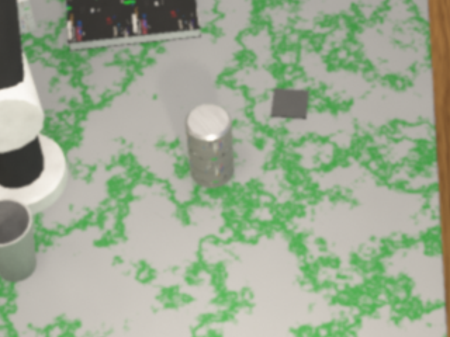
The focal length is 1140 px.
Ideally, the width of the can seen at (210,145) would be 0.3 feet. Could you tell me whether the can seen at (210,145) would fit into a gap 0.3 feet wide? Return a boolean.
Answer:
true
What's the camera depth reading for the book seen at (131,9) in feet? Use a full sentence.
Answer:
The scene depth at the book seen at (131,9) is 6.2 feet.
